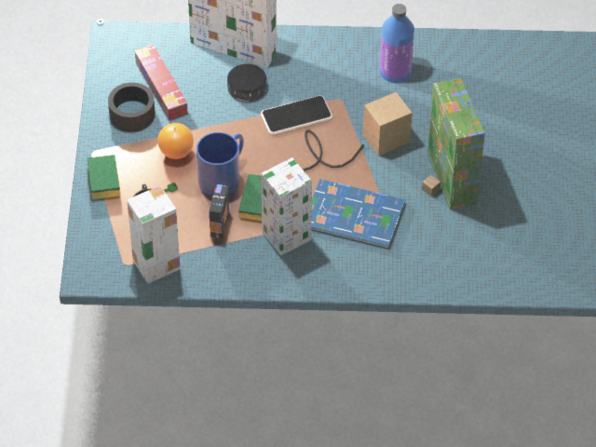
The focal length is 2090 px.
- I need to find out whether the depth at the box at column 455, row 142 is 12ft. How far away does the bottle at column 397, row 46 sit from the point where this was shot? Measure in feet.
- approx. 14.5ft
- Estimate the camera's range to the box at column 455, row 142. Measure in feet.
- approx. 13.6ft
